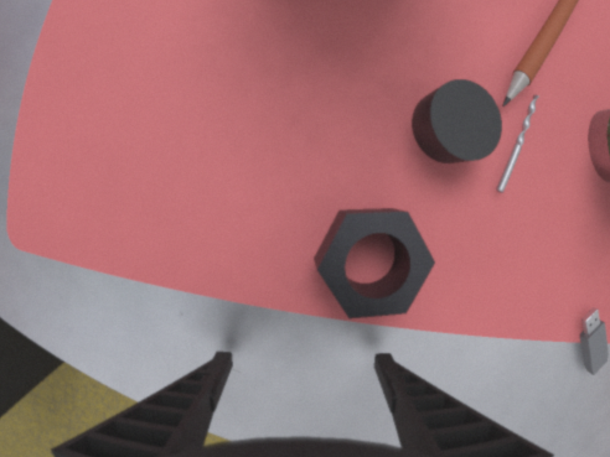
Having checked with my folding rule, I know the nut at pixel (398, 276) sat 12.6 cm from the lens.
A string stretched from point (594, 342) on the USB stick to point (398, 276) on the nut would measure 14.7 cm.
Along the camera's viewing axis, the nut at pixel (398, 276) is 12.6 cm out.
